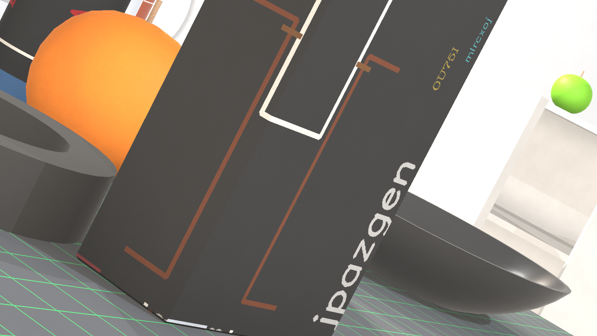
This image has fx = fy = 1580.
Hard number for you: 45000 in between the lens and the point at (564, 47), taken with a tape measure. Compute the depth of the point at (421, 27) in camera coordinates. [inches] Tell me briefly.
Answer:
19.4 in from the camera.
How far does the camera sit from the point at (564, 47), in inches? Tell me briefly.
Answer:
I think there's been a mix-up: it looks like 184 in, not 45000 in.
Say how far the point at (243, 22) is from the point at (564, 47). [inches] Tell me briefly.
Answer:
It's about 169 in.
